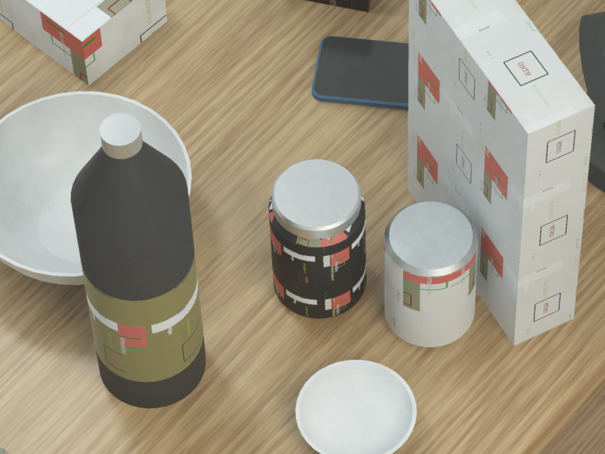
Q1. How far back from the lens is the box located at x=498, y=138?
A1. Roughly 1.93 m.

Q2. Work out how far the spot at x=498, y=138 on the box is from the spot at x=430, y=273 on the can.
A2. Roughly 0.14 m.

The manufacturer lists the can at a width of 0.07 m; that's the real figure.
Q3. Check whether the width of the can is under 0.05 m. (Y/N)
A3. N.

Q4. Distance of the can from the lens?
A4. Roughly 1.94 m.

